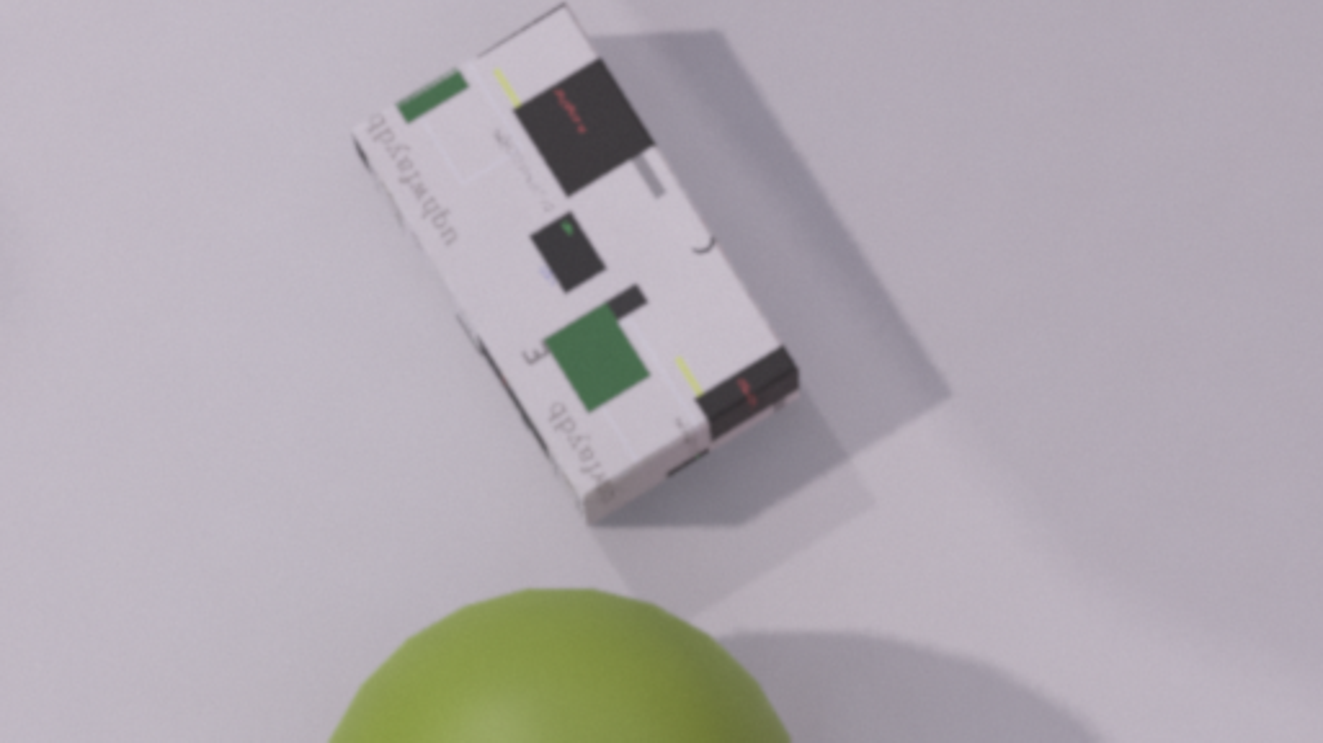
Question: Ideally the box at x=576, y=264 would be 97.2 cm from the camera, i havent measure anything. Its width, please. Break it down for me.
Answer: Depth ~ 117.7 cm
Edges: (468, 330), (686, 194)
Size in the image = sqrt((686 - 468)**2 + (330 - 194)**2) = 257 px
Focal length ~ 6960 px
Physical size = depth * size in the image / focal length = 117.7 * 257 / 6960 = 4.3 cm
